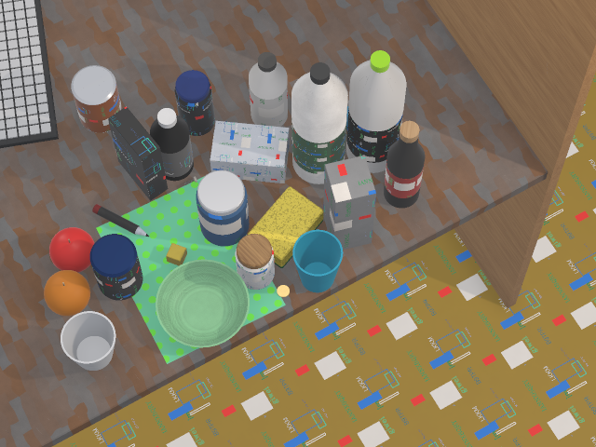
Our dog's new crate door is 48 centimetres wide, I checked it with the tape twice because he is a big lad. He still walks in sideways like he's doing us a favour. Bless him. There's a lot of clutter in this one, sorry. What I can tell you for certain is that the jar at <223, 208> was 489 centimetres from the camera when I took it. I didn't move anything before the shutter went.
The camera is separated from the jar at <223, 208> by 489 centimetres.
